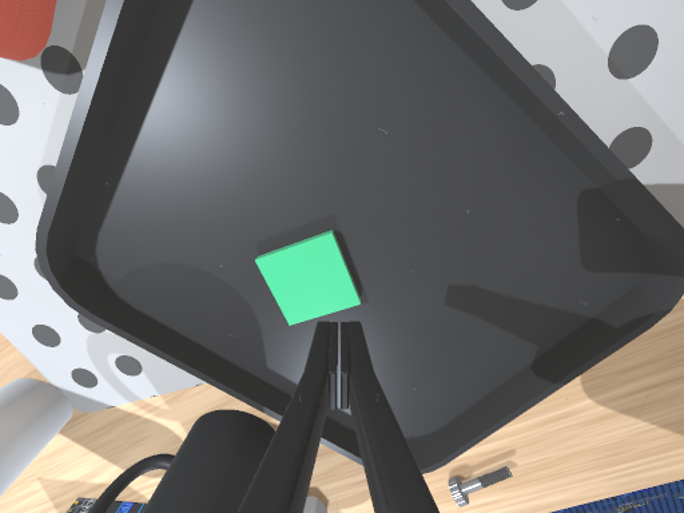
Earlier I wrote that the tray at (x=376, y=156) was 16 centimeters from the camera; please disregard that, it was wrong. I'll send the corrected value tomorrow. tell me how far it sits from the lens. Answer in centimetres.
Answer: 14.2 centimeters
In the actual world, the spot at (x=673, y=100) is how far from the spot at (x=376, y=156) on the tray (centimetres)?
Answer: 14.6 centimeters
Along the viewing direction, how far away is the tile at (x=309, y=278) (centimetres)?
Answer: 16.3 centimeters
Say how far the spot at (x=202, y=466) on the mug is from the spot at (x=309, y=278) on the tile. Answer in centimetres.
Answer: 15.2 centimeters
